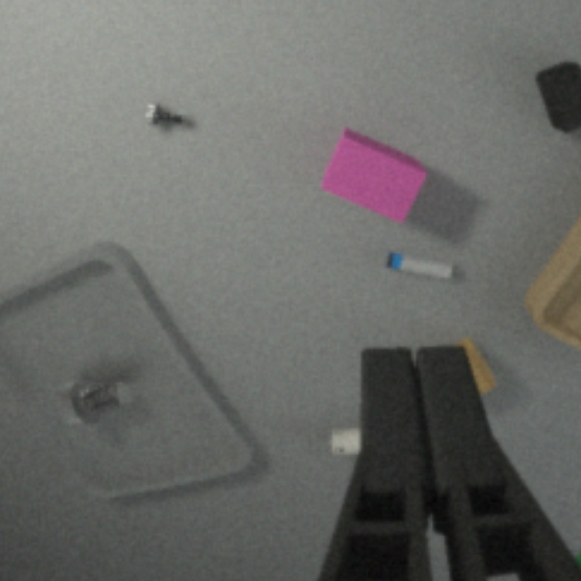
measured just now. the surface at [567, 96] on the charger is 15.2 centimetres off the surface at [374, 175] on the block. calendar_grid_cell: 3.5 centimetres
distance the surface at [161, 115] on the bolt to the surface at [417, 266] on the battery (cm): 22.7
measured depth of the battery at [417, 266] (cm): 39.9
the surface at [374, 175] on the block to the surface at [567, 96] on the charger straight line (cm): 15.2
